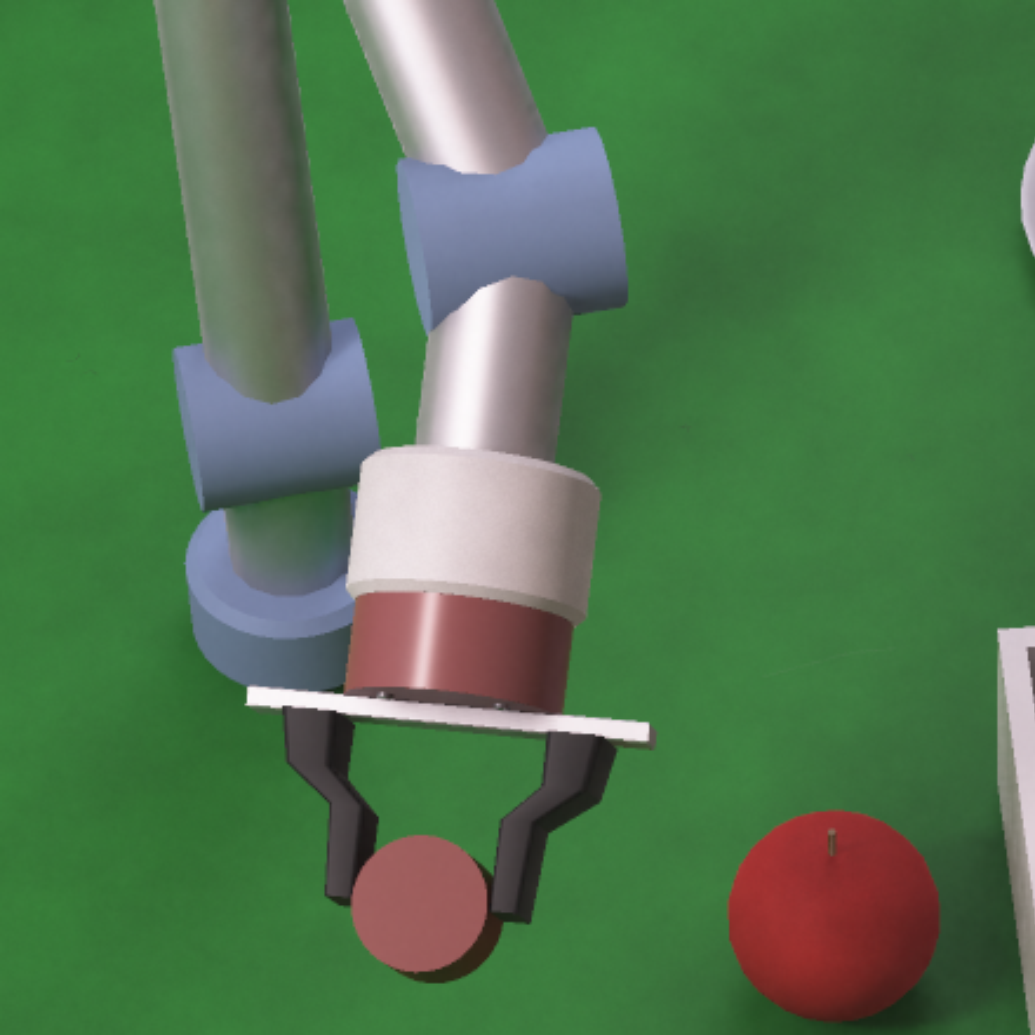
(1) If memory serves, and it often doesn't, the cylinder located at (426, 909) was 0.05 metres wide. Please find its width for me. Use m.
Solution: 0.04
